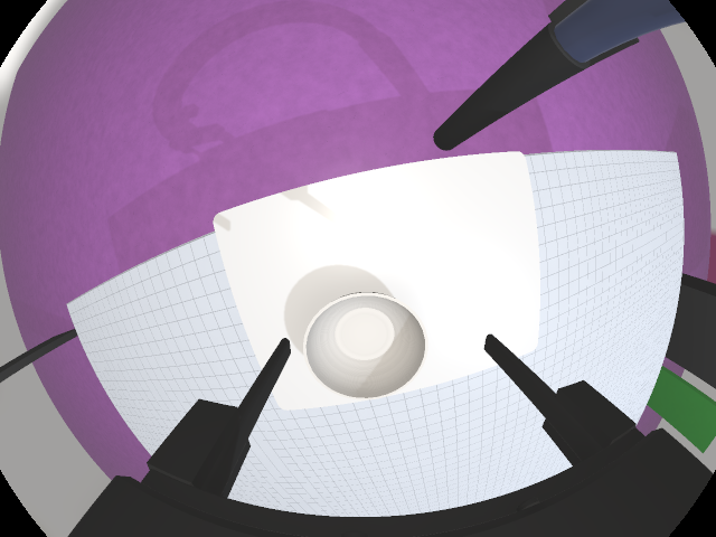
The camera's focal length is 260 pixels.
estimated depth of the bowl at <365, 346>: 10.8 inches
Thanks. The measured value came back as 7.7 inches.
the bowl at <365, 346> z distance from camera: 7.7 inches
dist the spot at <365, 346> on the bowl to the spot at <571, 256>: 8.4 inches
